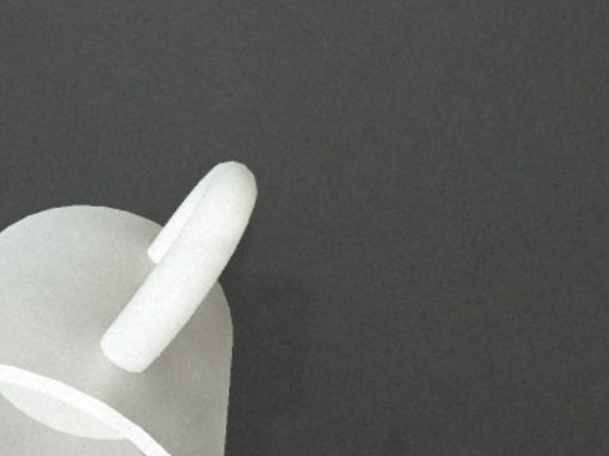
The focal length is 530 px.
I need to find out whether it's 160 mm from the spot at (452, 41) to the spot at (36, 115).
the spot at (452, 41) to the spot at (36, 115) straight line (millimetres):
112
